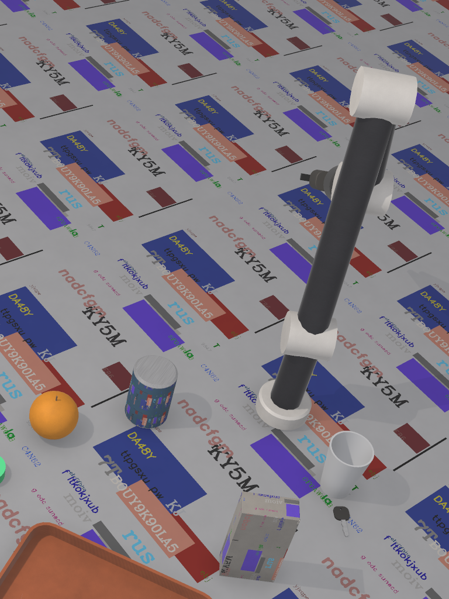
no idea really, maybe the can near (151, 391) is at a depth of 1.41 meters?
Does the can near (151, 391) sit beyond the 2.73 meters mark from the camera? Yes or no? no
